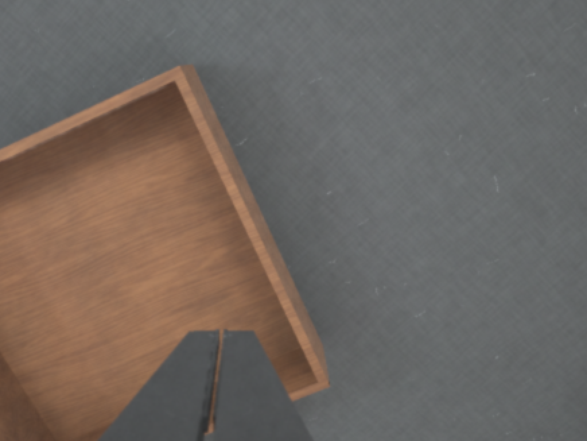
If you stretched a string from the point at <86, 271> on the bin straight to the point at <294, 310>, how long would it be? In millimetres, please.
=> Between the point at <86, 271> on the bin and the point at <294, 310>, the distance is 201 mm.
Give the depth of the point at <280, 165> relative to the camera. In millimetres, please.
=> The z-distance from the camera to the point at <280, 165> is 498 mm.
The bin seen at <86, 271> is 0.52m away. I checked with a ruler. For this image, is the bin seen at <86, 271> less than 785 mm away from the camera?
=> Yep.
